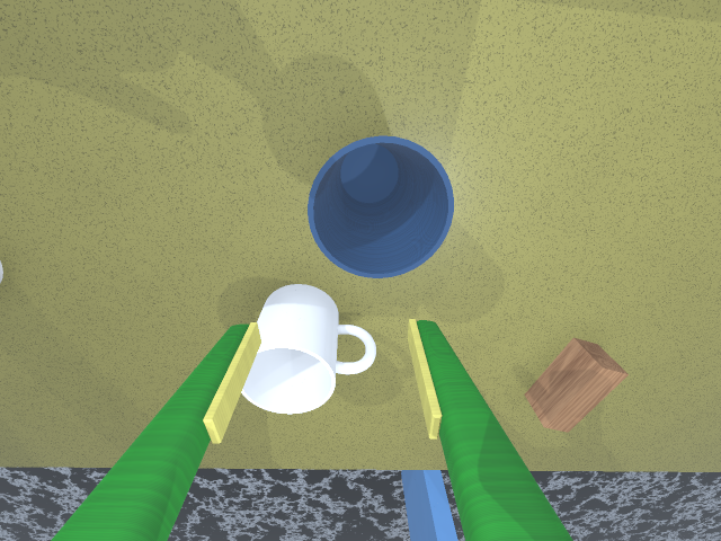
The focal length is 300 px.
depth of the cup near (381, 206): 252 mm
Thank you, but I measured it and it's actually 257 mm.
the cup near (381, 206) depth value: 257 mm
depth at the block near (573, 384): 342 mm
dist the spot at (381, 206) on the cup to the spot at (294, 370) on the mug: 186 mm
